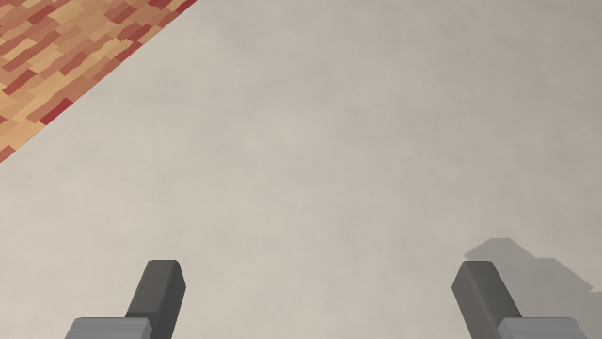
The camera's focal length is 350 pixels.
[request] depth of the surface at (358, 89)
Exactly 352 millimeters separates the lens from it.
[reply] According to the information above, 352 millimeters.
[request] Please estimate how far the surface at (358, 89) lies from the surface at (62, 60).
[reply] Straight line: 1056 millimeters.
